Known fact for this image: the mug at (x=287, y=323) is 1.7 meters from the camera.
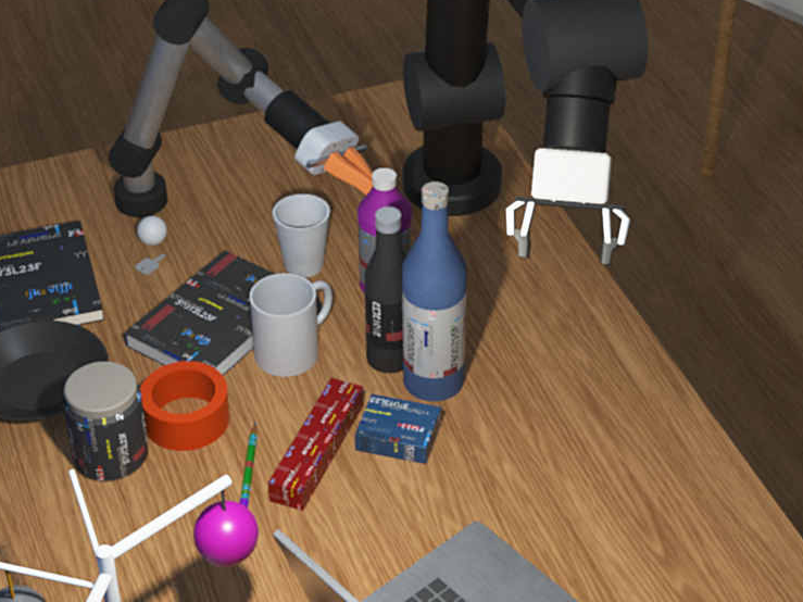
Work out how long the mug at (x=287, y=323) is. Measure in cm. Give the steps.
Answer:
Depth ≈ 170.0 cm (your figure)
Opposite edges: (291, 274), (291, 375)
Size in pixels = 375 - 274 = 101 px
Focal length ≈ 1790 px
Real size = depth * size in pixels / focal length = 170.0 * 101 / 1790 = 9.6 cm
